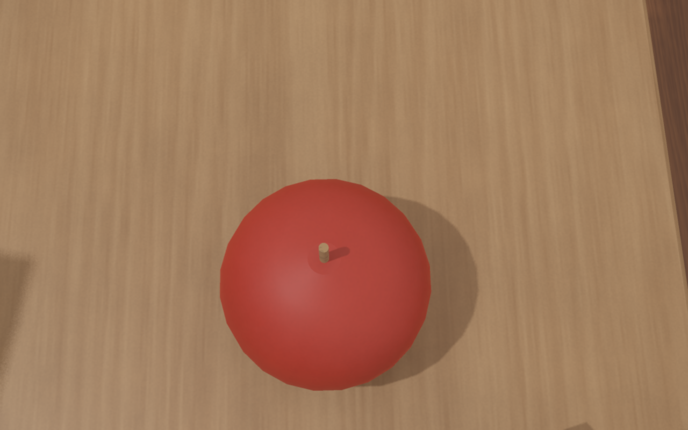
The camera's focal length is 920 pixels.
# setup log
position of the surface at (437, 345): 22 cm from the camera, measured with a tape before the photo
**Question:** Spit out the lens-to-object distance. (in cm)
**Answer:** 22 cm

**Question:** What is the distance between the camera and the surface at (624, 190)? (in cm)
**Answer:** 23.3 cm

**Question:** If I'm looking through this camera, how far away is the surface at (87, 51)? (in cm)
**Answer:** 24.4 cm

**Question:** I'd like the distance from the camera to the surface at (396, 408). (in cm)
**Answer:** 21.5 cm

